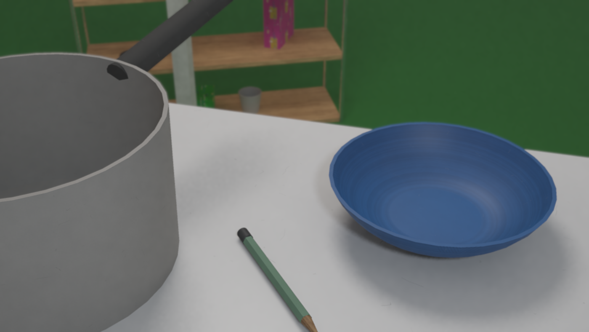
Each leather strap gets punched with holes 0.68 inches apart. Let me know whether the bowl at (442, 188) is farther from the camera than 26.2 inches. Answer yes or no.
no
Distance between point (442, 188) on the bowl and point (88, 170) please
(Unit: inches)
11.6
